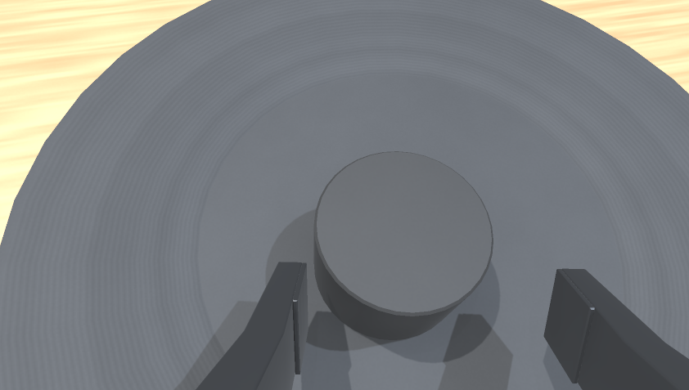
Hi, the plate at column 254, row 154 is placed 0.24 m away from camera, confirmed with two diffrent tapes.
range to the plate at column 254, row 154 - 0.24 m.
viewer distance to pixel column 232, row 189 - 0.229 m.
